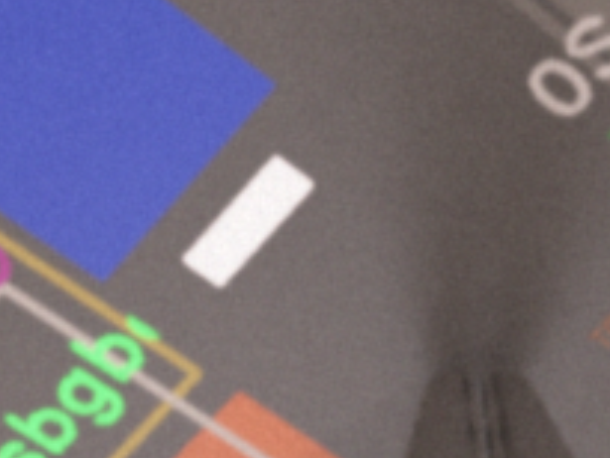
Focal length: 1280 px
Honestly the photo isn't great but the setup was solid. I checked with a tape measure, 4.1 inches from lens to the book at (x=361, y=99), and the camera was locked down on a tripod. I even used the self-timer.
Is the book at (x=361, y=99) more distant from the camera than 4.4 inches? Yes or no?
No.
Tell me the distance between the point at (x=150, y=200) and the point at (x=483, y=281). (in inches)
About 1.2 inches.
